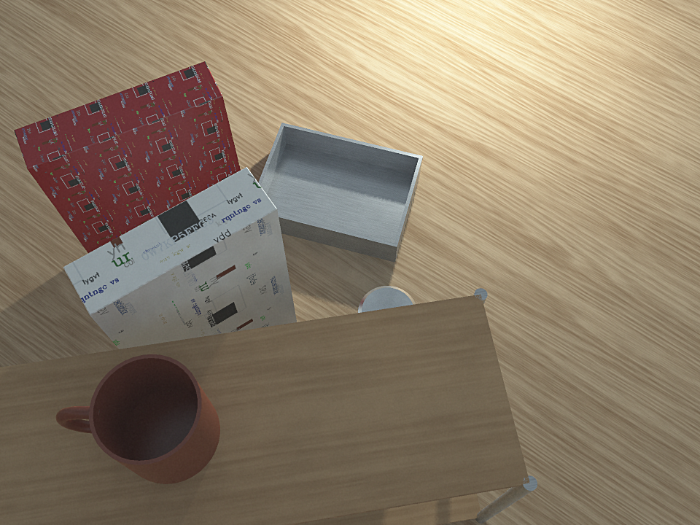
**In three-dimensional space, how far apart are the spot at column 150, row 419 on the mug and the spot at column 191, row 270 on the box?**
13.3 cm or so.

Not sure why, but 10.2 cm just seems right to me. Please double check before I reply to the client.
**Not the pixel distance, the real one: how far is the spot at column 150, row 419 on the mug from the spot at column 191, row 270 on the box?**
Straight line: 13.3 cm.

